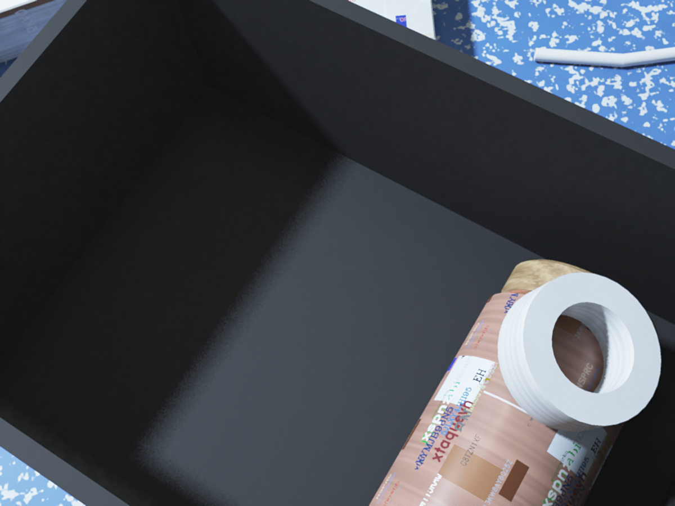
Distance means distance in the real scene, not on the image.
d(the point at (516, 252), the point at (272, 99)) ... 14 cm
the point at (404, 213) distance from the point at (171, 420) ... 14.6 cm
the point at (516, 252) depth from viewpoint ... 41.1 cm
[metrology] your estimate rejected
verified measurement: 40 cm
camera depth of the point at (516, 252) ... 40 cm
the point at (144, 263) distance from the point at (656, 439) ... 24.1 cm
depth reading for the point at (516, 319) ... 29.3 cm
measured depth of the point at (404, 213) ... 41.1 cm
